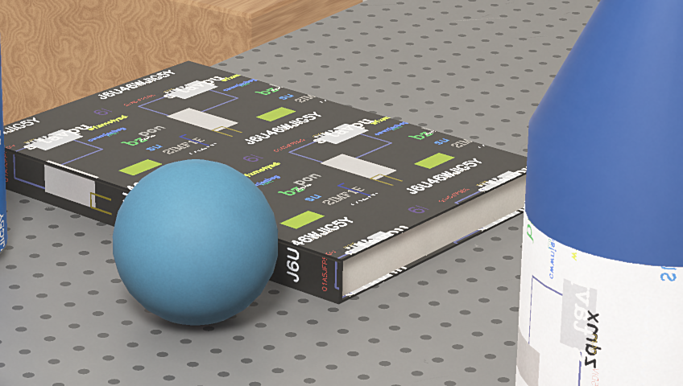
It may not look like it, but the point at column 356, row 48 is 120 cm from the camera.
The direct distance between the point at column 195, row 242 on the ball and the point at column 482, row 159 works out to 19 cm.
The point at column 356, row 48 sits 120 cm from the camera.
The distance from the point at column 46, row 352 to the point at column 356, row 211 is 15 cm.
